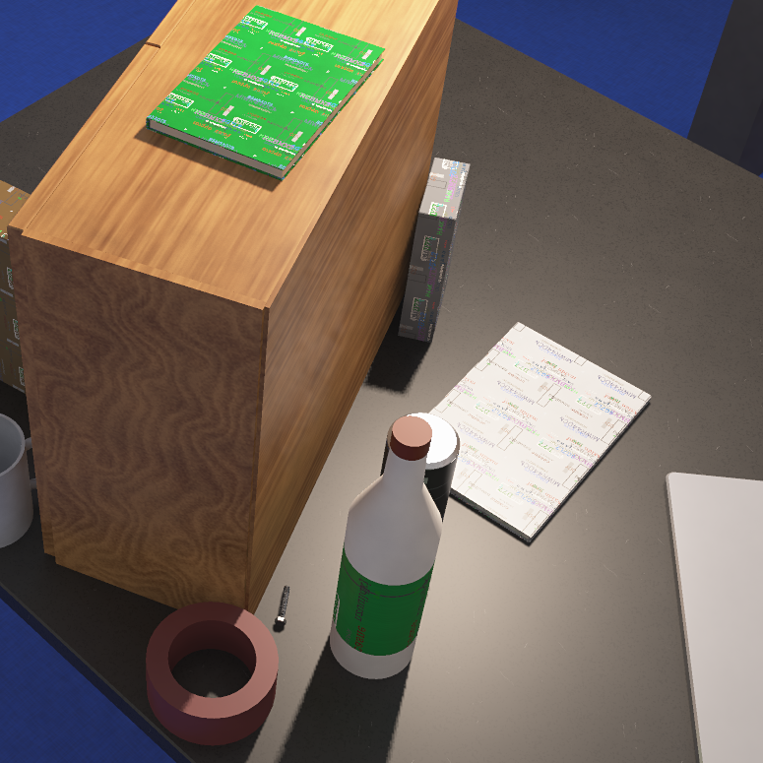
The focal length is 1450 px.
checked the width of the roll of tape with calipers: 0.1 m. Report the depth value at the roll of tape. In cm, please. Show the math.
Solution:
Physical size = 10.0 cm, as given
Opposite edges: (147, 673), (277, 673)
Size in pixels = 277 - 147 = 130 px
Distance = focal length * physical size / size in pixels = 1450 * 10.0 / 130 = 111.5 cm
